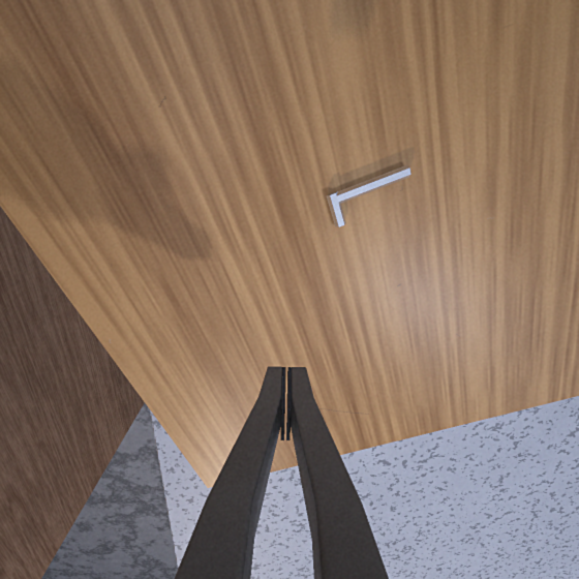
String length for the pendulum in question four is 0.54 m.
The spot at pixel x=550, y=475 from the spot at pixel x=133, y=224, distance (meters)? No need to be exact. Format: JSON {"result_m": 0.47}
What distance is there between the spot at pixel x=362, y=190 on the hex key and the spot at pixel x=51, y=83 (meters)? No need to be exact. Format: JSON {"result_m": 0.18}
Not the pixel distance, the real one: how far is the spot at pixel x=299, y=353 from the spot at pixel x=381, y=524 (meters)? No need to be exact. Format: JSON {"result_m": 0.27}
